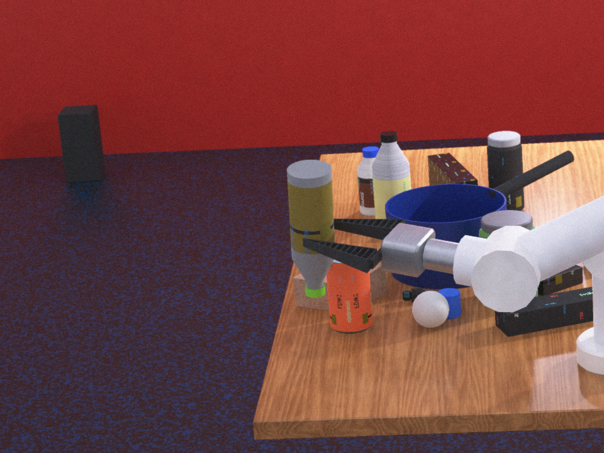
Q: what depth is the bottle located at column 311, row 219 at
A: 260 cm
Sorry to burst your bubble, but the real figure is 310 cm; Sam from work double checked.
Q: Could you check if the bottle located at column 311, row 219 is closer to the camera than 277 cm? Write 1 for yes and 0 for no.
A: 0
